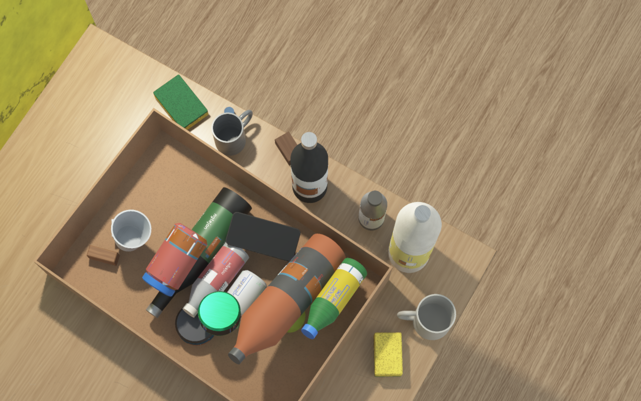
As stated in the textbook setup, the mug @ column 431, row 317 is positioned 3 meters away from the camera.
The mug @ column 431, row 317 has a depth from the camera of 3 meters.
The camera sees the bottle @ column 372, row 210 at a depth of 2.92 meters.
